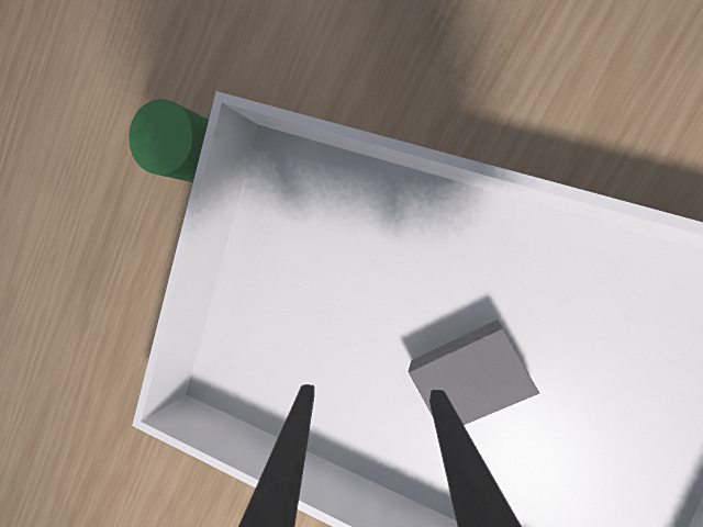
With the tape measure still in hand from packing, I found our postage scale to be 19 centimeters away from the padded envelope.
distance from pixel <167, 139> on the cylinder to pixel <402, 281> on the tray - 14 centimeters.
